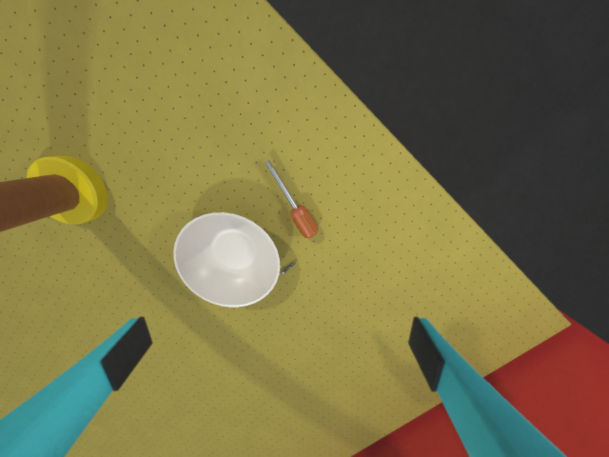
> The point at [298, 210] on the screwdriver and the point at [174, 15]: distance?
approx 0.252 m
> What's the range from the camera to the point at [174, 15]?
Around 0.256 m.
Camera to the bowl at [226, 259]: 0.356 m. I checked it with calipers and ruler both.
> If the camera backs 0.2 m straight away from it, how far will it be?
That comes to 0.556 m.
